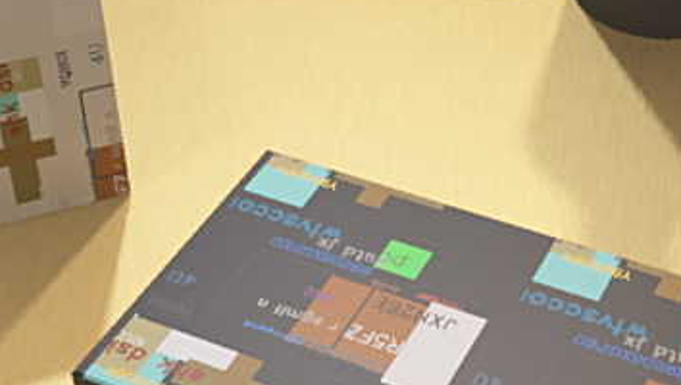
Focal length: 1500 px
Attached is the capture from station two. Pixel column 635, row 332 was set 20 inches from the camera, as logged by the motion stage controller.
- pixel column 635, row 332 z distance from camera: 20 inches
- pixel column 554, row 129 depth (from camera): 29 inches
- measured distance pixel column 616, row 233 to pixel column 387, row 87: 6 inches
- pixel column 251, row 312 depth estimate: 21 inches
